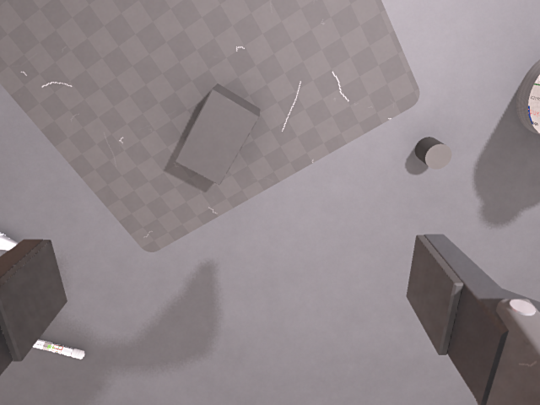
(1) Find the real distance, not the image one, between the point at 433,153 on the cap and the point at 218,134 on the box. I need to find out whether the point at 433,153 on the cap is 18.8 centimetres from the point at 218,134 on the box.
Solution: Roughly 16.6 centimetres.
